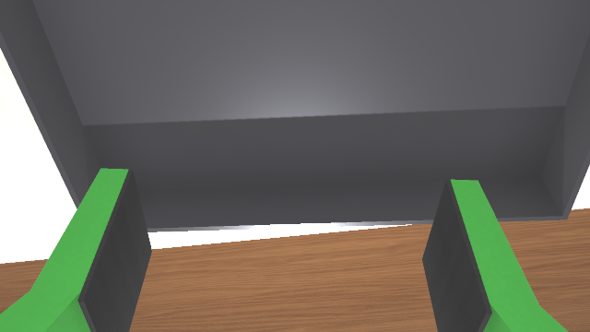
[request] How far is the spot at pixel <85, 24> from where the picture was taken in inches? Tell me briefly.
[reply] Roughly 11 inches.
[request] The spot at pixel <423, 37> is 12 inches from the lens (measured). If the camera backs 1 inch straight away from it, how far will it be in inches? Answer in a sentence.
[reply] That comes to 13 inches.
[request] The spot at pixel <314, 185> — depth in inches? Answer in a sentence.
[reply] It's 15 inches away.
